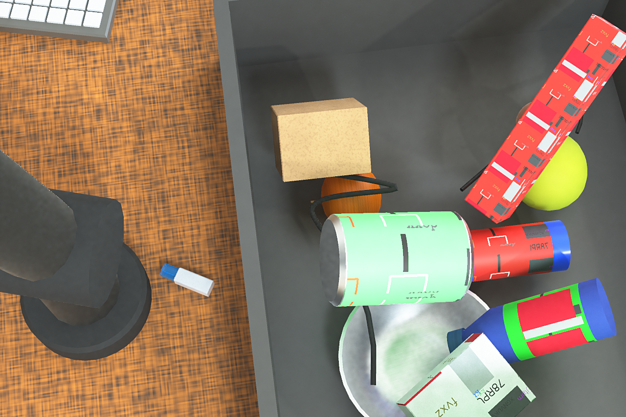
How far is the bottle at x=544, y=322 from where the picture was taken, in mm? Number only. 798
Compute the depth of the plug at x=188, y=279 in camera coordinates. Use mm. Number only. 911
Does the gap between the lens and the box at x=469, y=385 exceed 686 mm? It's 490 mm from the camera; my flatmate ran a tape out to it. no
